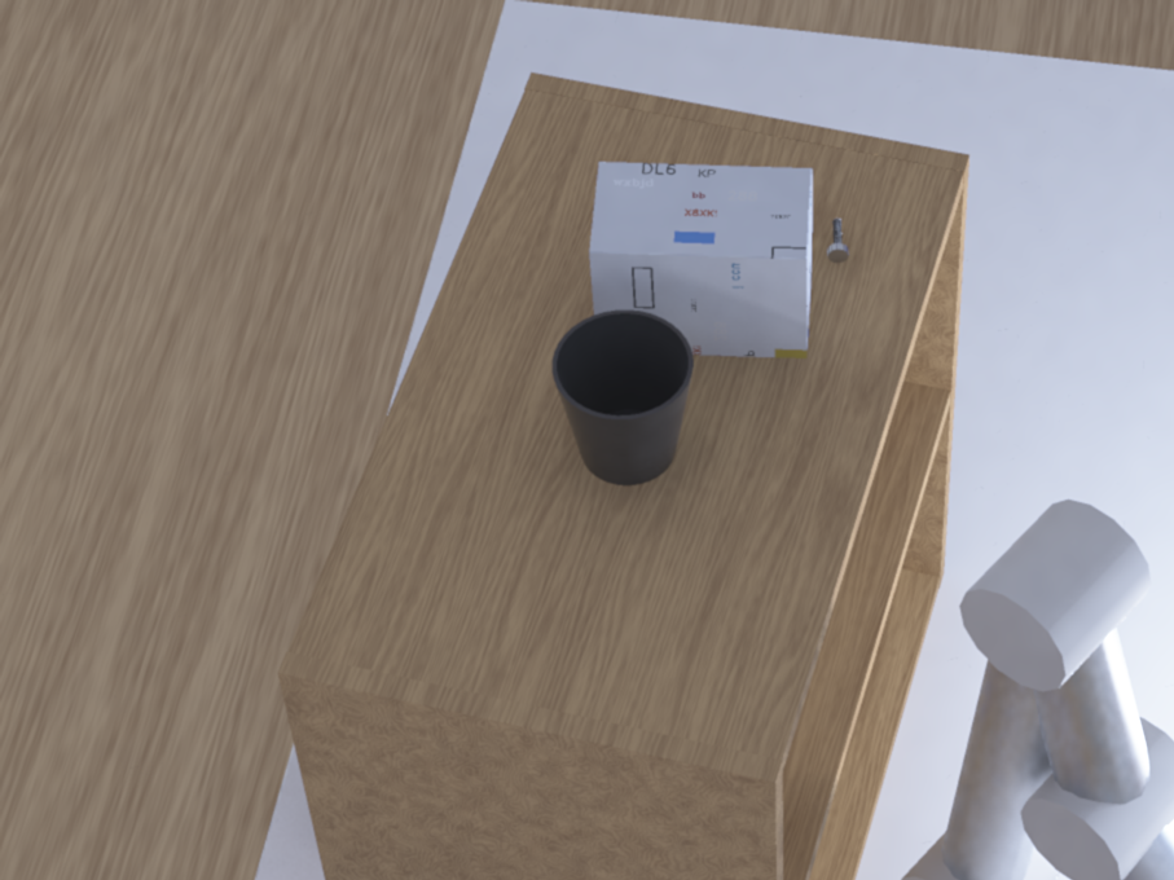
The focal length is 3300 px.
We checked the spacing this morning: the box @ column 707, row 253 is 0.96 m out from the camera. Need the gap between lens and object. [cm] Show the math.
Depth = 96.0 cm (from the question)
There's nothing to calculate: the depth is 96.0 cm.
